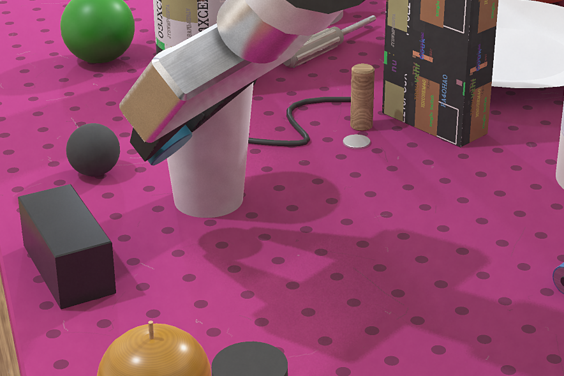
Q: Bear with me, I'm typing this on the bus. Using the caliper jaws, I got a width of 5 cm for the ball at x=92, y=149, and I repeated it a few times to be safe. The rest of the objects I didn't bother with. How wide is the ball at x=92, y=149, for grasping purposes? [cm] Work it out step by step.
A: True size = 5.0 cm (from the question)
No estimate is needed, so the answer is 5.0 cm.
